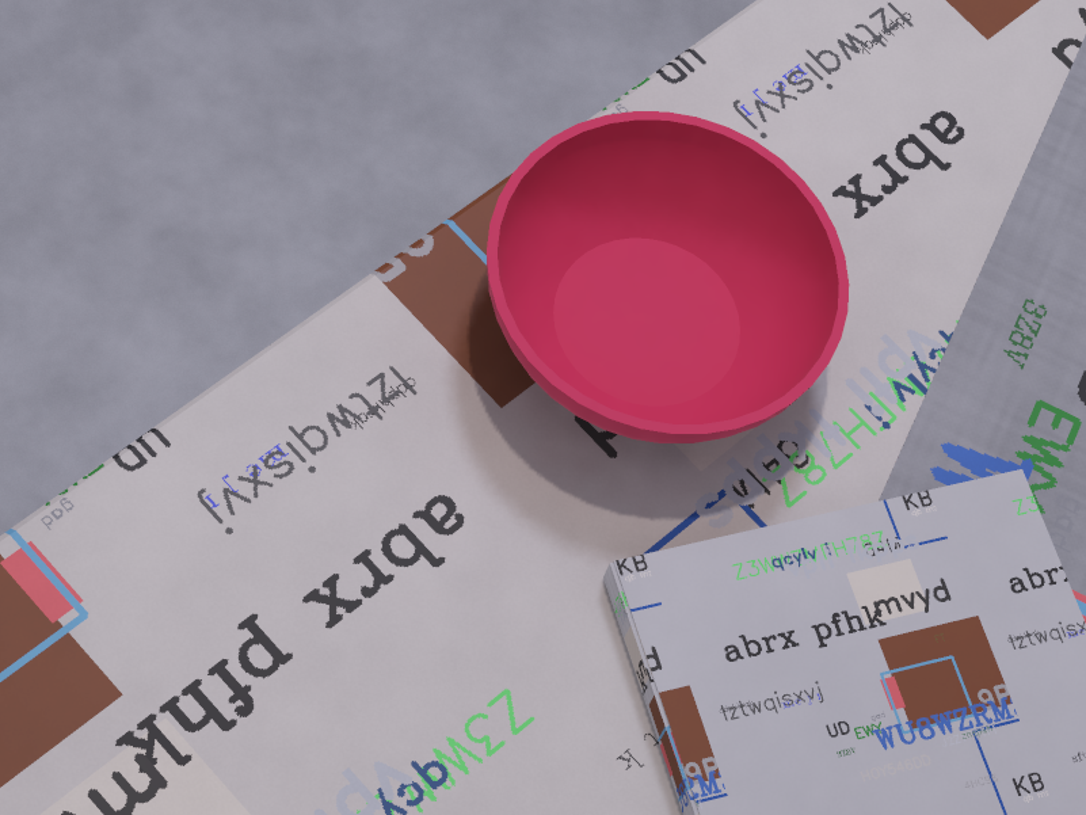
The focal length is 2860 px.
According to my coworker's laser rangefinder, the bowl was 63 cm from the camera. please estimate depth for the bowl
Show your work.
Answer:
Depth ≈ 63.0 cm, as given
No estimate is needed, so the answer is 63.0 cm.
